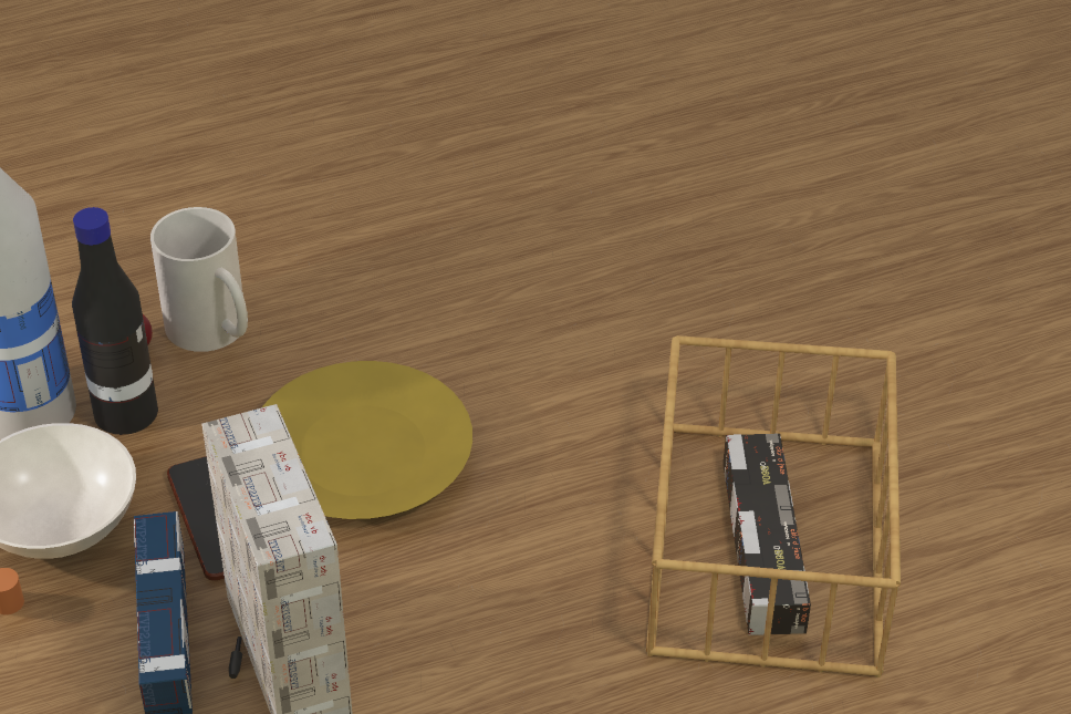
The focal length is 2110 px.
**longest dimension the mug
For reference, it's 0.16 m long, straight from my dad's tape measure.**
0.16 m.

